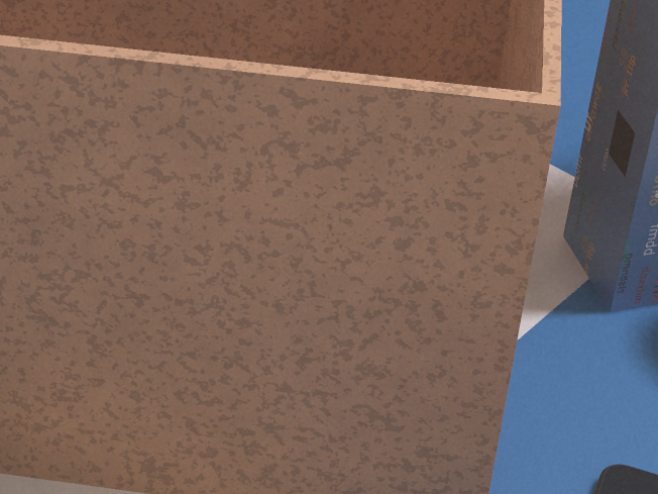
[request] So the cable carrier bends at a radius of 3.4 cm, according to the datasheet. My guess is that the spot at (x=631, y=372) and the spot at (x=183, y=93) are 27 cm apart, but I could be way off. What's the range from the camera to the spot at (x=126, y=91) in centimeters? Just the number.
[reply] 52.4
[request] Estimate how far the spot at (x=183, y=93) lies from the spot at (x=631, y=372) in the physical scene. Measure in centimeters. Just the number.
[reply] 30.1
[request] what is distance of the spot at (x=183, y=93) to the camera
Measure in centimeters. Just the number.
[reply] 52.2
